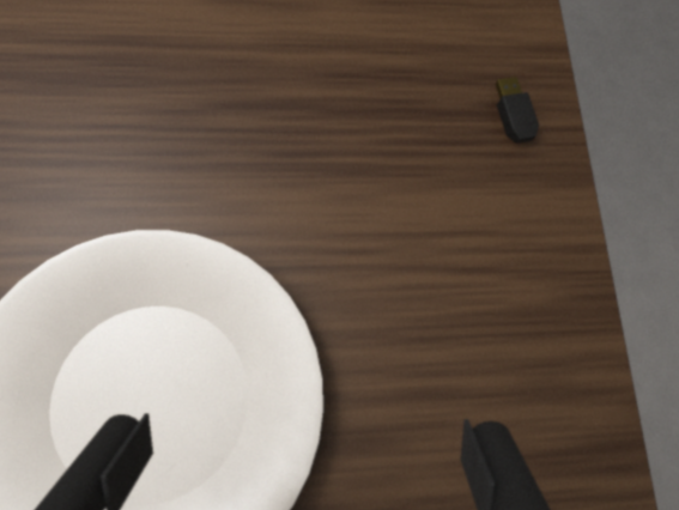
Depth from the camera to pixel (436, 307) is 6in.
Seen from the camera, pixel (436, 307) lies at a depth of 6in.
